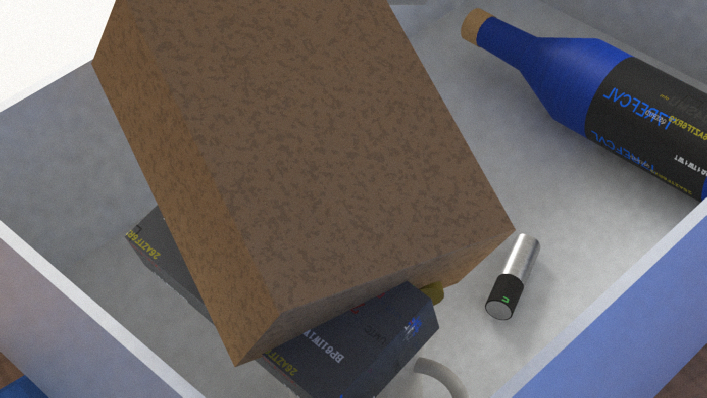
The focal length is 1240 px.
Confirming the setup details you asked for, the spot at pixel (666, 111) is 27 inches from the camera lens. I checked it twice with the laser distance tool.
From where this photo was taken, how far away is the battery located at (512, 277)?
25.6 inches
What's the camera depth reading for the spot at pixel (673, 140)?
26.8 inches
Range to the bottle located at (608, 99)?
27.7 inches
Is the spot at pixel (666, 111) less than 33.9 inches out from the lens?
Yep
